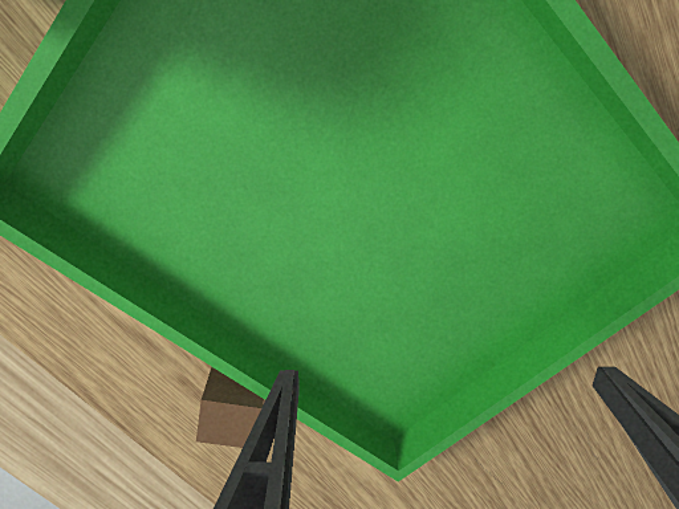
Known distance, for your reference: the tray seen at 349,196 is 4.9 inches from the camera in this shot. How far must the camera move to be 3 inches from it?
Going by the figure you gave, it's 1.9 inches.
